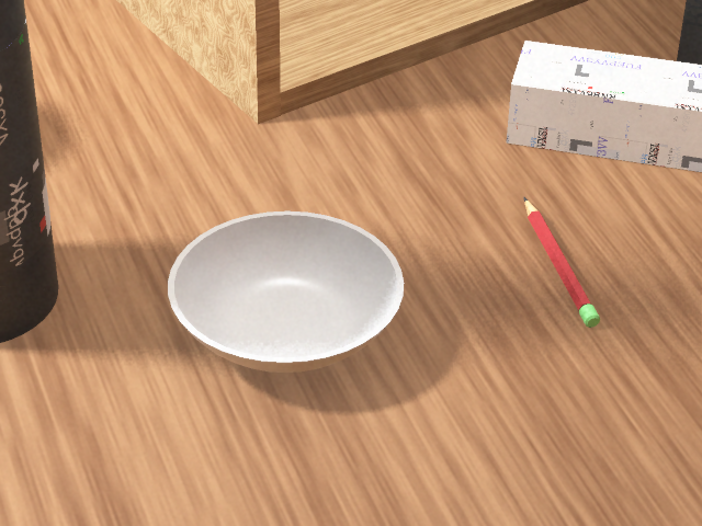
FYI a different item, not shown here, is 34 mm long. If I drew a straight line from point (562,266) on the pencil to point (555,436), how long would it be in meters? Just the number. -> 0.11
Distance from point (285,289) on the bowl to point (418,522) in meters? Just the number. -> 0.155
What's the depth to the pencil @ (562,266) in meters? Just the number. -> 0.826
